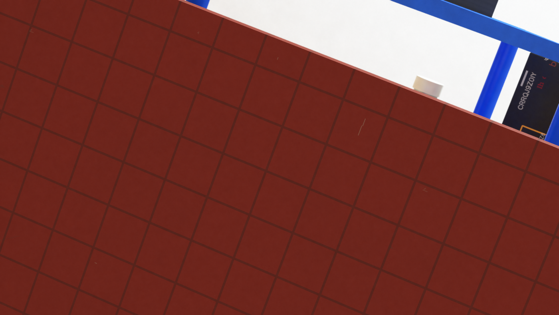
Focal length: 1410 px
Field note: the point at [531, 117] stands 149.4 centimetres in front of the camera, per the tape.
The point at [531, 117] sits 149.4 centimetres from the camera.
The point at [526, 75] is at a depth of 149.3 centimetres.
